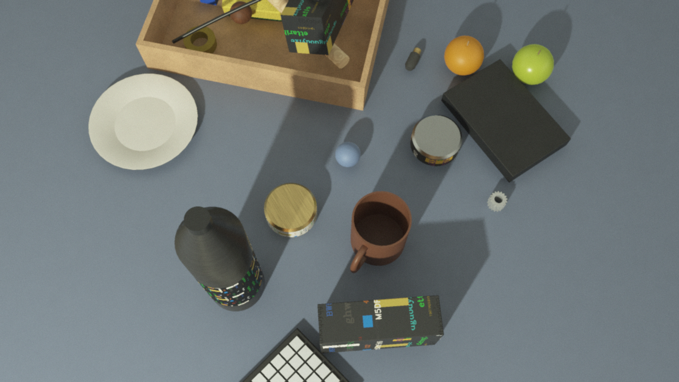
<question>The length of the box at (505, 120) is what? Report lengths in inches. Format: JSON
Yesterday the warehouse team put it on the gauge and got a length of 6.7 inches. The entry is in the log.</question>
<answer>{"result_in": 6.7}</answer>
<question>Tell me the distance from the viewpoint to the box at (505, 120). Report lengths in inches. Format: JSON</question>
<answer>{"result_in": 38.1}</answer>
